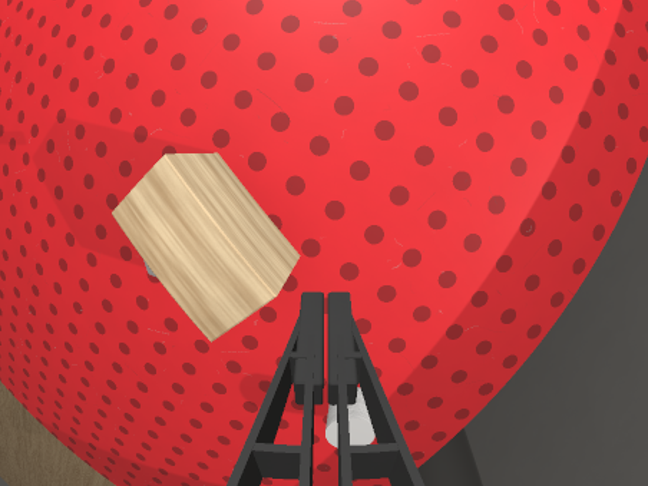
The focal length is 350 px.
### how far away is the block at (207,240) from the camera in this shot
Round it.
about 18 cm

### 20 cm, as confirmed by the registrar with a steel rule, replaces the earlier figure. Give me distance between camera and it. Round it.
20 cm

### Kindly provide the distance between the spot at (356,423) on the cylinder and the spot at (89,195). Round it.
about 32 cm

